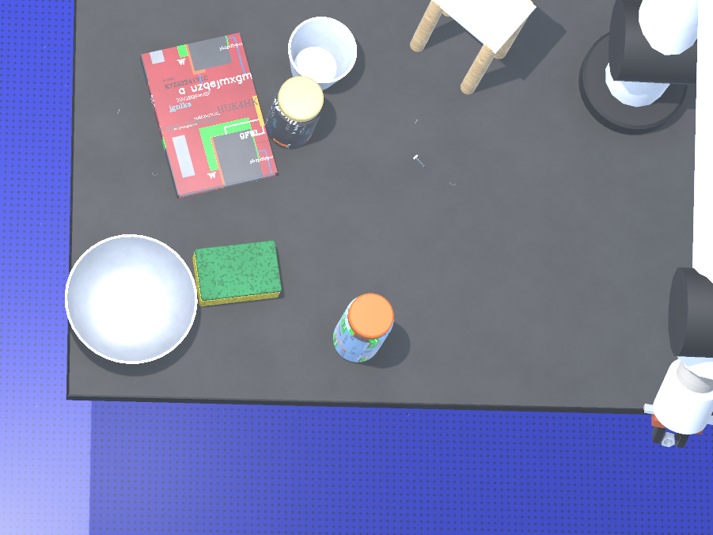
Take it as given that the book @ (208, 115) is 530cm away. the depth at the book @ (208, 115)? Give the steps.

Distance from the camera ~ 530.0 cm (given)
No estimate is needed, so the answer is 530.0 cm.
